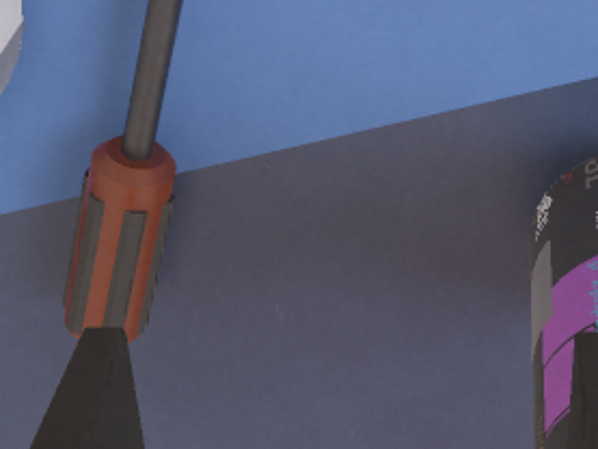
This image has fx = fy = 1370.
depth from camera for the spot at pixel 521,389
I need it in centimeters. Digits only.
37.5

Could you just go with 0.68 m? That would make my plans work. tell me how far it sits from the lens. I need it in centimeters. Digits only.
37.5

